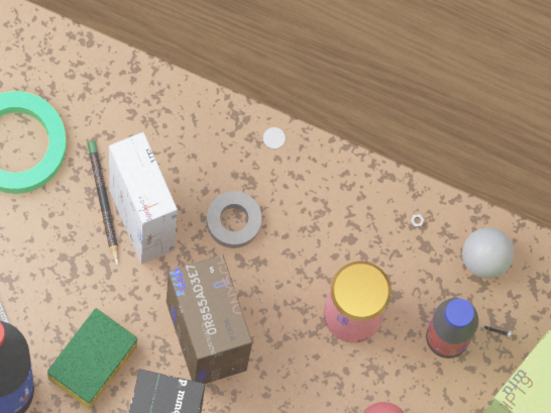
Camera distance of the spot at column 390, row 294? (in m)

3.43

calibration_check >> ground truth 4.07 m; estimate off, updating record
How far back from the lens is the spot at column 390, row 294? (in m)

4.07

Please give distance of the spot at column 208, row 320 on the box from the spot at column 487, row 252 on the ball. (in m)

0.4

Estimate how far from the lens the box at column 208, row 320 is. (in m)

4.01

